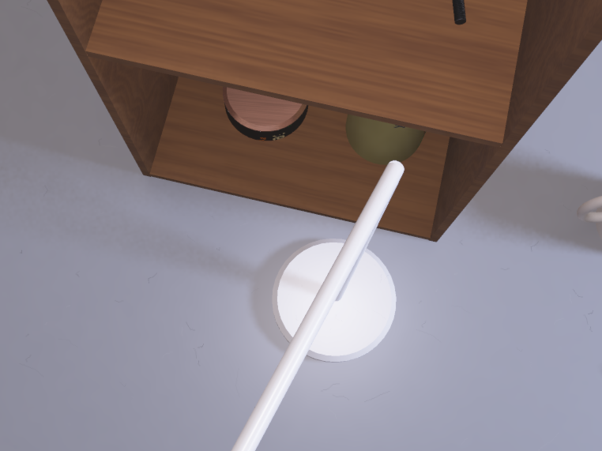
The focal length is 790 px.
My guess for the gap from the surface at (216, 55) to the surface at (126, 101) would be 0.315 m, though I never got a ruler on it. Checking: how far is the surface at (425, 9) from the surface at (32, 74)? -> The distance from the surface at (425, 9) to the surface at (32, 74) is 0.455 m.
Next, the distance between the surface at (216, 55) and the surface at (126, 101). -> A straight line from the surface at (216, 55) to the surface at (126, 101) would be 0.146 m long.
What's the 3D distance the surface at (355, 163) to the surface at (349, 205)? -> Straight-line distance, the surface at (355, 163) to the surface at (349, 205): 0.045 m.
